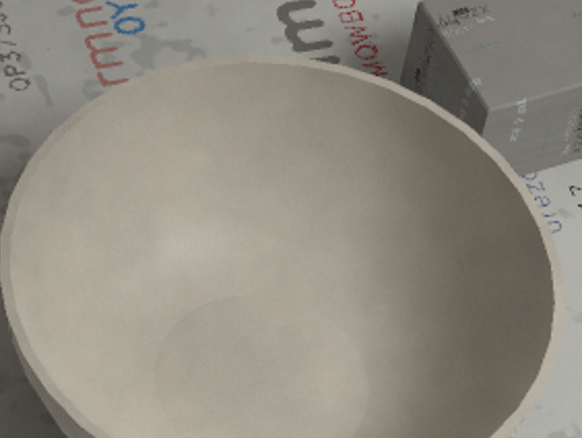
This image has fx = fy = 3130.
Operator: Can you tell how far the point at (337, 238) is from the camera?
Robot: 92.7 cm.
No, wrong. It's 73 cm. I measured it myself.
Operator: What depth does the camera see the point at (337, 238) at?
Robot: 73 cm.
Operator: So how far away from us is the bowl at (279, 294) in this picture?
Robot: 72.6 cm.
